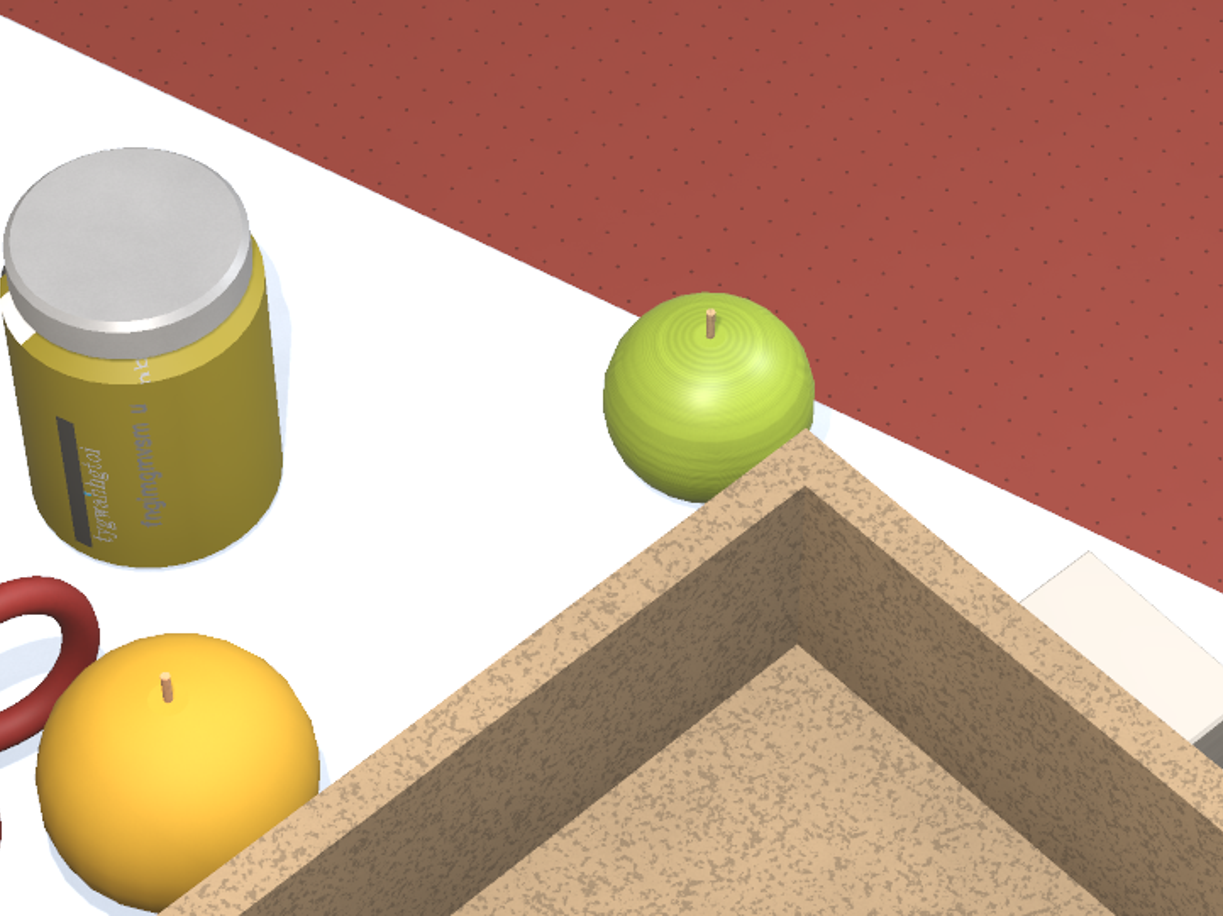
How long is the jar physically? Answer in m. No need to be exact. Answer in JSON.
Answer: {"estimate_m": 0.12}
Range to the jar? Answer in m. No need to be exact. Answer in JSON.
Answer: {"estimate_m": 1.15}
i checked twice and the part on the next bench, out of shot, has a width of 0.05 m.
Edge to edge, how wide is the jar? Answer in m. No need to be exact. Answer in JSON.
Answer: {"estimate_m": 0.07}
